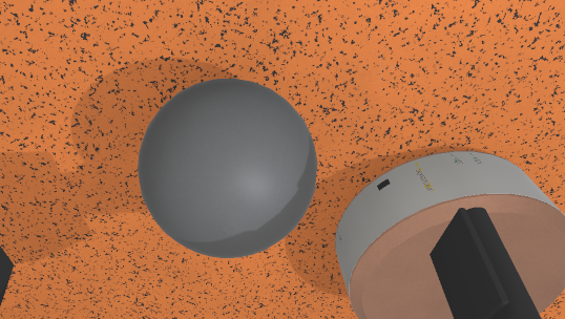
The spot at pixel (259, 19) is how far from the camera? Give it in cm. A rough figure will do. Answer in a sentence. The depth of the spot at pixel (259, 19) is 15 cm.
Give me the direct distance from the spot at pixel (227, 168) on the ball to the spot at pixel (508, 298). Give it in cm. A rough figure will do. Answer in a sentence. The 3D distance between the spot at pixel (227, 168) on the ball and the spot at pixel (508, 298) comes to 7 cm.
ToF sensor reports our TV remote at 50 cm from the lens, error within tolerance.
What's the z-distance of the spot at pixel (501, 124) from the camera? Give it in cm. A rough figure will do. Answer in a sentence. The camera is separated from the spot at pixel (501, 124) by 18 cm.
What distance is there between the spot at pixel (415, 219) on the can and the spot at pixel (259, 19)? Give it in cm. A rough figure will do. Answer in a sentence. Measured in 3D, the distance from the spot at pixel (415, 219) on the can to the spot at pixel (259, 19) is 9 cm.
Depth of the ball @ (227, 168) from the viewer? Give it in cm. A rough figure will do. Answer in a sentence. The camera sees the ball @ (227, 168) at a depth of 11 cm.
